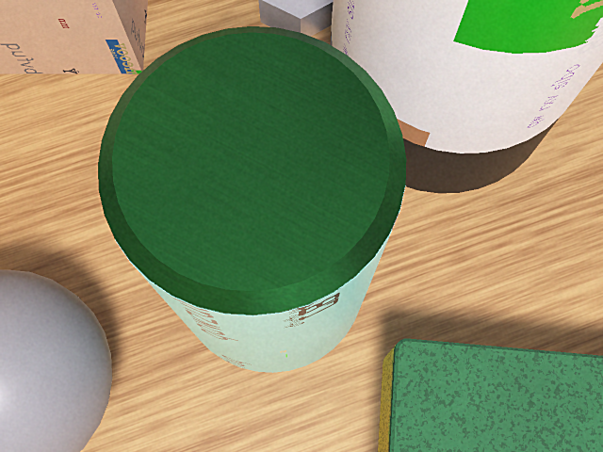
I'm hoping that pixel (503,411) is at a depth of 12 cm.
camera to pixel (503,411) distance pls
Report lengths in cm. 22.3
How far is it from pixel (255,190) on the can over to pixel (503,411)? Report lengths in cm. 11.5
